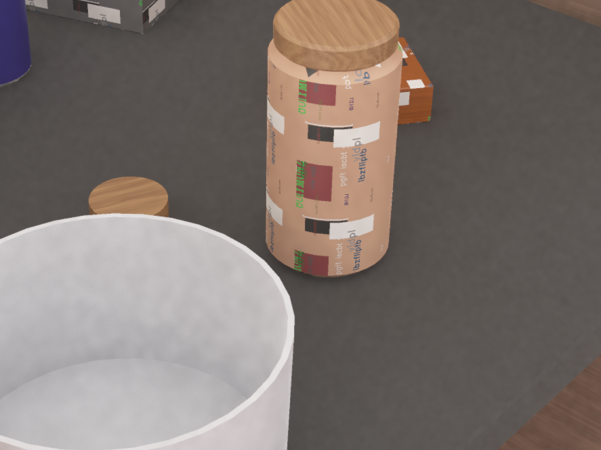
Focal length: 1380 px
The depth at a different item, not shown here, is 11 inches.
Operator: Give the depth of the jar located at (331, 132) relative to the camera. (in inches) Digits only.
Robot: 29.2
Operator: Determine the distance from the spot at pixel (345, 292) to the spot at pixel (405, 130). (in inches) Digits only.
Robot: 7.3
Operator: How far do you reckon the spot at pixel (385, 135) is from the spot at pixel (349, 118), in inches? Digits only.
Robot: 1.2
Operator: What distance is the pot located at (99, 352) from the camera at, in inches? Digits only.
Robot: 28.9
